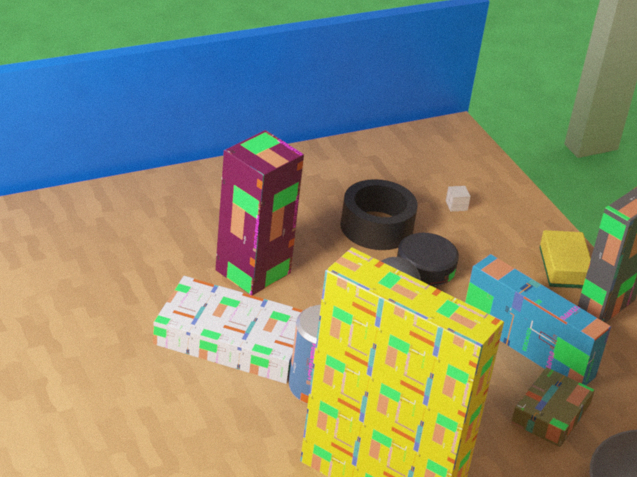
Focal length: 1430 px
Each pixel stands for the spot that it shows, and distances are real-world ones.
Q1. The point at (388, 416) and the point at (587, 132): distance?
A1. 1.95 m

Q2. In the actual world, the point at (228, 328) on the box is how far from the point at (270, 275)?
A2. 0.15 m

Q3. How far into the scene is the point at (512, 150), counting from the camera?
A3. 3.44 m

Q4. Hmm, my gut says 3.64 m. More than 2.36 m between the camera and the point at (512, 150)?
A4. yep

